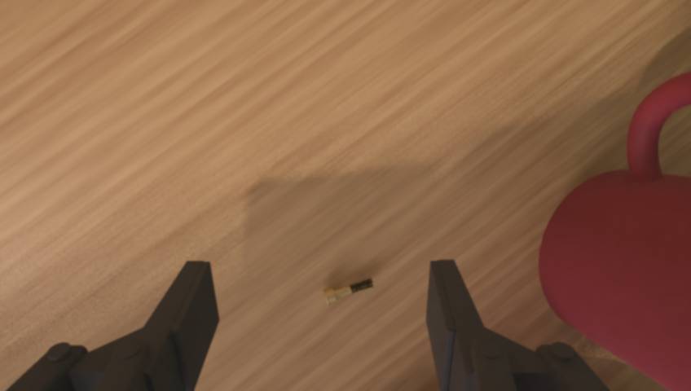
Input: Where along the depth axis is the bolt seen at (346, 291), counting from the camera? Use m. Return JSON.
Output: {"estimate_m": 0.18}
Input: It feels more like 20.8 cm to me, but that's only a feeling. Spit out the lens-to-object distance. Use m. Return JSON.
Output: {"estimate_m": 0.18}
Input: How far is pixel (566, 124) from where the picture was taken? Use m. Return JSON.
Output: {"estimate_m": 0.192}
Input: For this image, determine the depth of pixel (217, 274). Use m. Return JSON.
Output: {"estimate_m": 0.175}
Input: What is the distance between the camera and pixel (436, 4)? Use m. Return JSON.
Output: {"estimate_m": 0.176}
